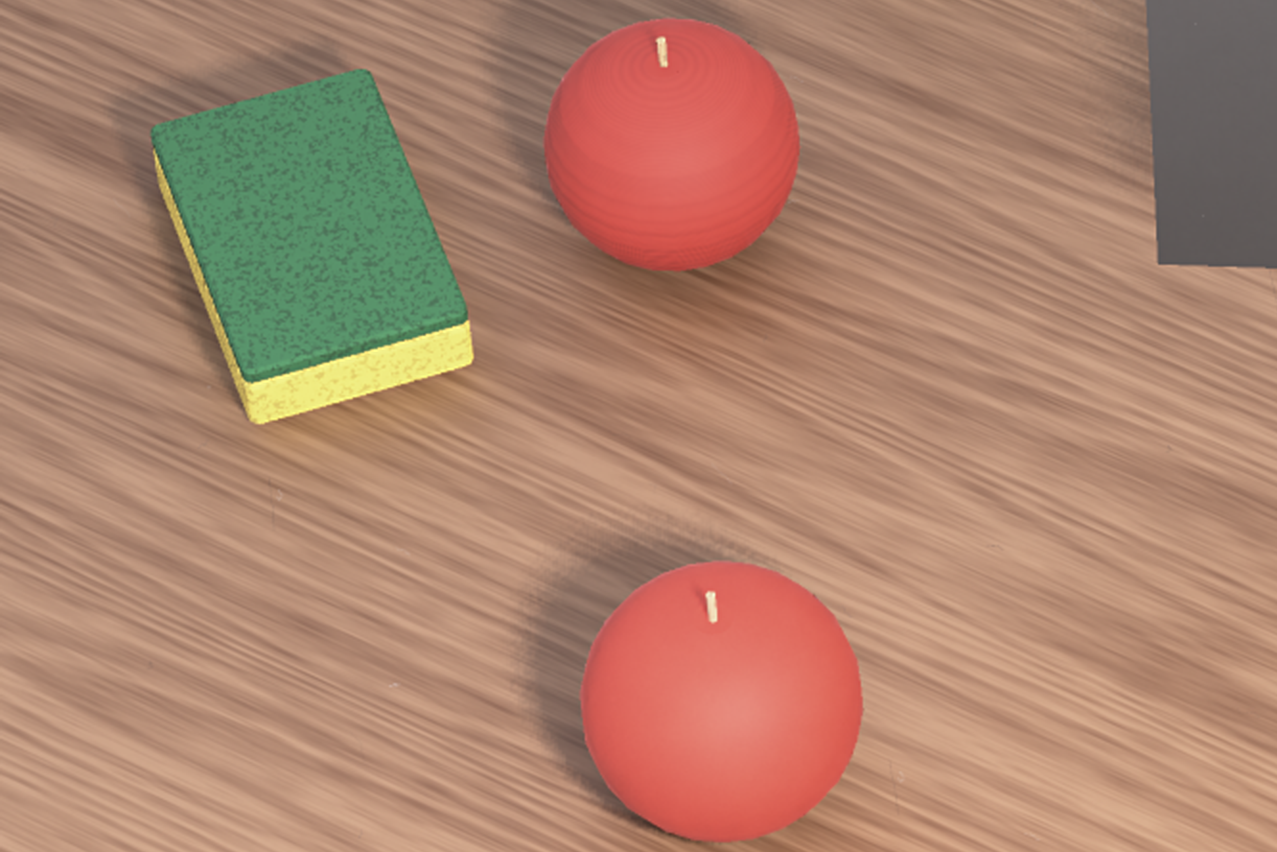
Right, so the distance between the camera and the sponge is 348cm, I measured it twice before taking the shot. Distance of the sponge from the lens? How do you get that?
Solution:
Distance from the camera = 348.0 cm (your figure)
There's nothing to calculate: the depth is 348.0 cm.
